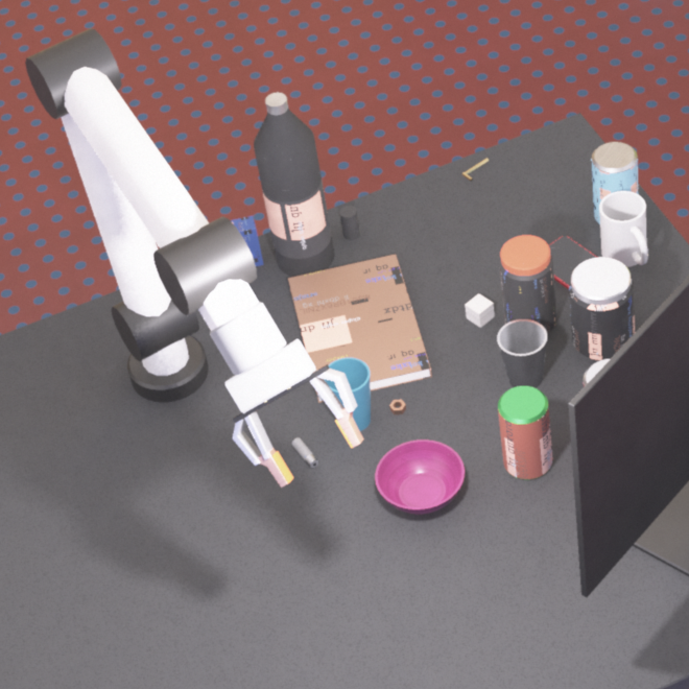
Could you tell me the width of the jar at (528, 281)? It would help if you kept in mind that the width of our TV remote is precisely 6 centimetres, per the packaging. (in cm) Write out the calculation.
Distance from the camera ~ 294.8 cm
Edge pixels: (502, 286), (554, 282)
Apparent size = sqrt((554 - 502)**2 + (286 - 282)**2) = 52 px
Focal length ~ 2120 px
True size = distance from the camera * apparent size / focal length = 294.8 * 52 / 2120 = 7.2 cm
